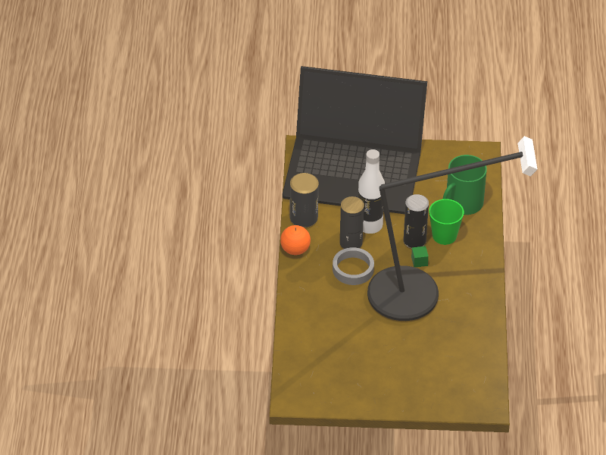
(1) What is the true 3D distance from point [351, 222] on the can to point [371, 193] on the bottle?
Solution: 0.08 m
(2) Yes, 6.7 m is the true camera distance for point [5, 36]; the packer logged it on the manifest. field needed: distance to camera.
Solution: 6.7 m, going by the figure you gave.
